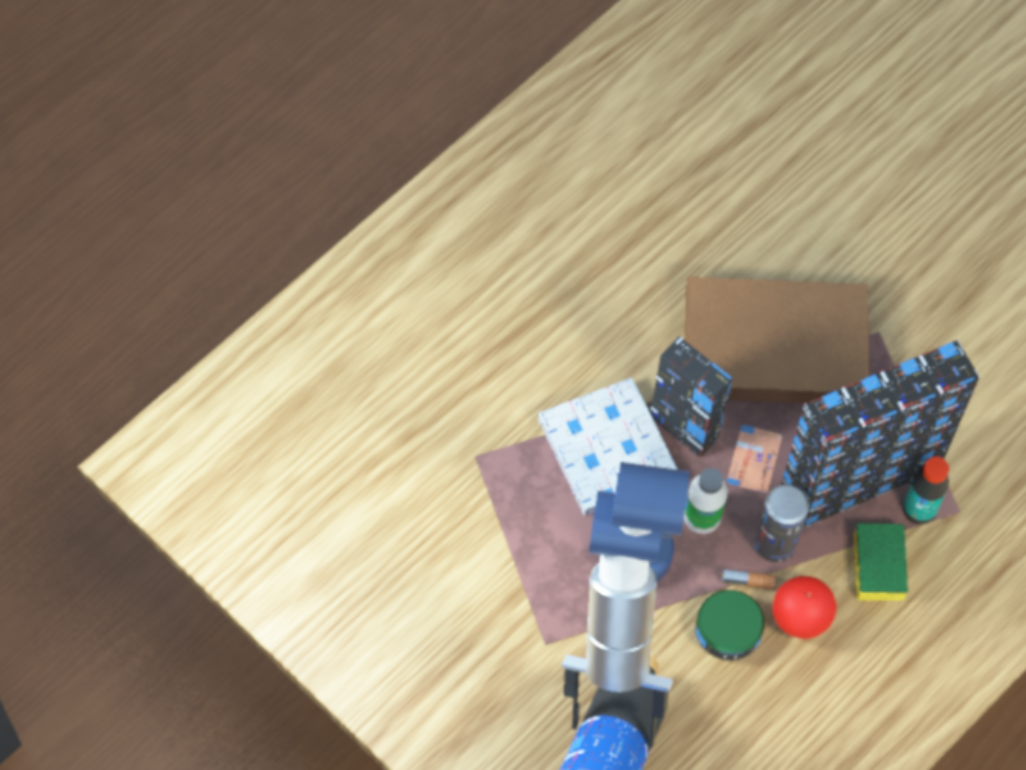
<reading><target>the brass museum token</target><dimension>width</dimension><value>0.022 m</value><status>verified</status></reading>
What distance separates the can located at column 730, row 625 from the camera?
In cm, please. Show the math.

Actual span ~ 8.6 cm
Edges: (695, 624), (764, 624)
Span in pixels = 764 - 695 = 69 px
Focal length ~ 2590 px
Depth = focal length * actual span / span in pixels = 2590 * 8.6 / 69 = 322.8 cm
